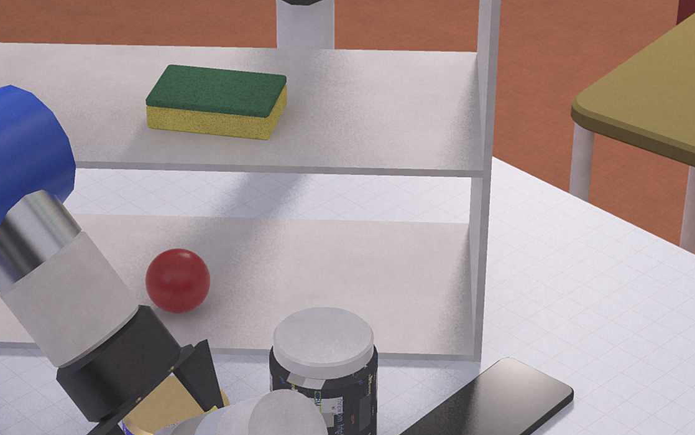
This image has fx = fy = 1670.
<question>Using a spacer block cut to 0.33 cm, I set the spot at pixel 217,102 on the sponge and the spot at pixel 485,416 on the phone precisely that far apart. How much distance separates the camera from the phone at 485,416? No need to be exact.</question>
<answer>Roughly 1.34 metres.</answer>
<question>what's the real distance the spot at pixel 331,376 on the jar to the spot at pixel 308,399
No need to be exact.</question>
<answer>Roughly 0.17 metres.</answer>
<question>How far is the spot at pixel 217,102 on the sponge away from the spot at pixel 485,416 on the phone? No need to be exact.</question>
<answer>I think there's been a mix-up: it looks like 0.33 metres, not 0.33 cm.</answer>
